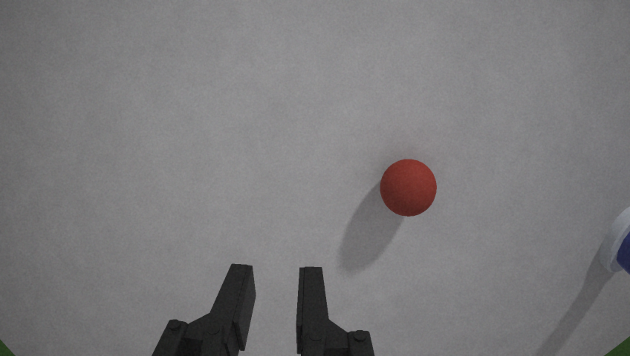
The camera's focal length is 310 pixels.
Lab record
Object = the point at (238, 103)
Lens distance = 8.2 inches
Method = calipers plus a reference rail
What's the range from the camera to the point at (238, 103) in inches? 8.2 inches.
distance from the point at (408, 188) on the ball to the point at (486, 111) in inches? 3.6 inches.
